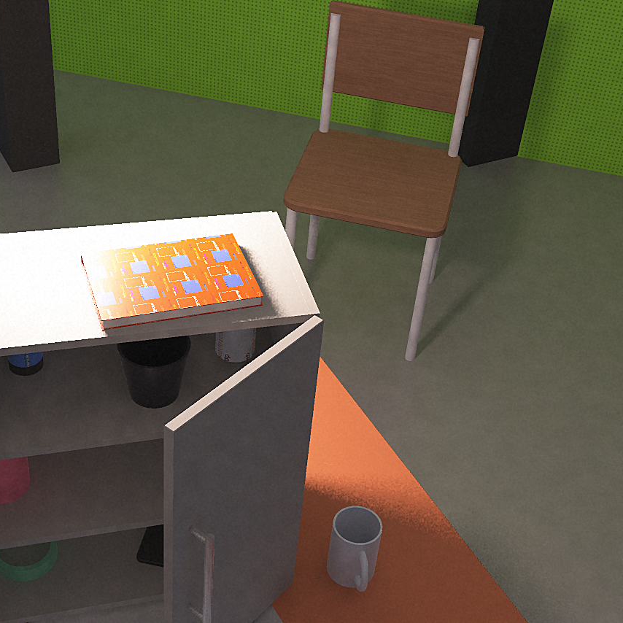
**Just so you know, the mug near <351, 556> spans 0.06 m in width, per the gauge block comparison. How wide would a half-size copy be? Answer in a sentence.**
That would be 0.03 m.

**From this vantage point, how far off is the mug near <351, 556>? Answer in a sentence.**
The z-distance from the camera to the mug near <351, 556> is 1.36 m.

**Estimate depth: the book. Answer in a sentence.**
The z-distance from the camera to the book is 1.13 m.

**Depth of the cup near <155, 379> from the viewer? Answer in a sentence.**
Seen from the camera, the cup near <155, 379> lies at a depth of 1.16 m.

